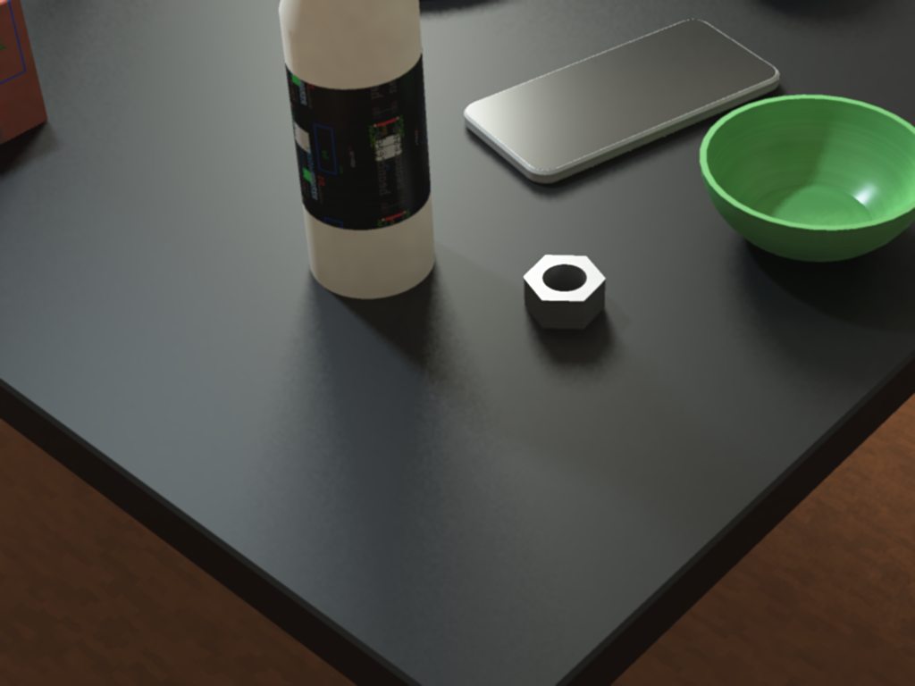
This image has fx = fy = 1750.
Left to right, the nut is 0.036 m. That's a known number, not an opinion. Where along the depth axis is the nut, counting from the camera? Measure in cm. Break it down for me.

Actual span = 3.6 cm (from the question)
Edge pixels: (524, 292), (604, 292)
Span in pixels = 604 - 524 = 80 px
Distance = focal length × actual span / span in pixels = 1750 × 3.6 / 80 = 78.8 cm
